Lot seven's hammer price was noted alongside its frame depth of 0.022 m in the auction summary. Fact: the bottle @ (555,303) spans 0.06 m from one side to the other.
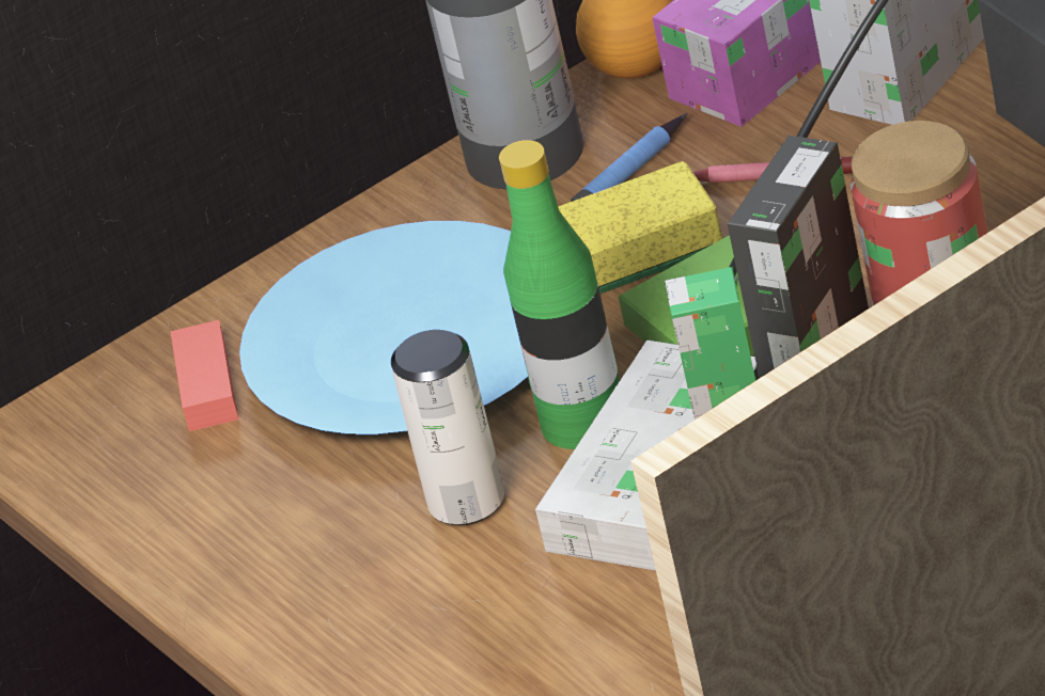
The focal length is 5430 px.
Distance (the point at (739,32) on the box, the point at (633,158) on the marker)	0.12 m
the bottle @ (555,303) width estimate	0.06 m
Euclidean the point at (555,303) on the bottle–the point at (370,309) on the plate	0.27 m
